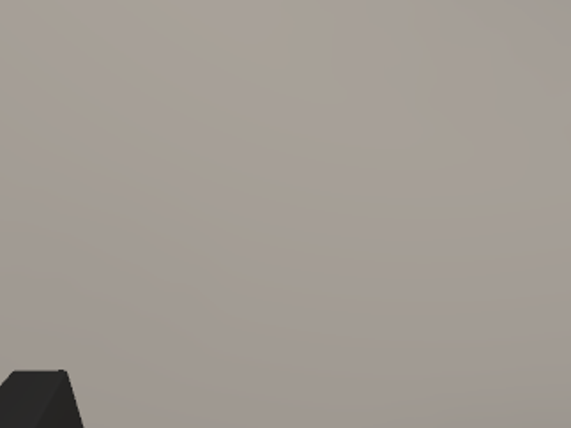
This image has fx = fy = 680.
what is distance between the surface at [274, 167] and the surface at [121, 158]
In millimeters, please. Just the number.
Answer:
26
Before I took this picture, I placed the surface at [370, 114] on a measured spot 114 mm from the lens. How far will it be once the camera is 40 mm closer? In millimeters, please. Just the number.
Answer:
74
